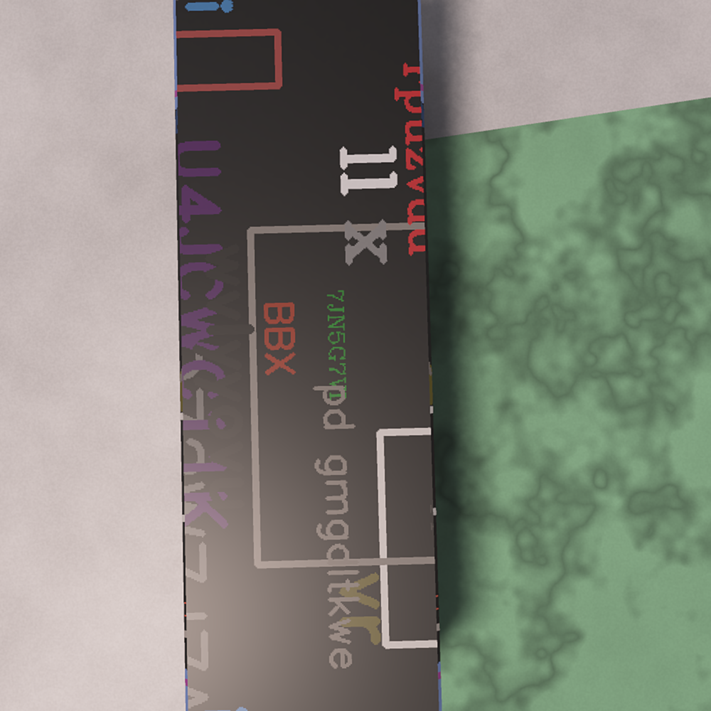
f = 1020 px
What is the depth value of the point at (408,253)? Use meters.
Around 0.264 m.
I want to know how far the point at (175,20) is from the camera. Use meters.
Around 0.267 m.
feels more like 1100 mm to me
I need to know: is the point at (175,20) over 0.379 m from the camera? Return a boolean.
False
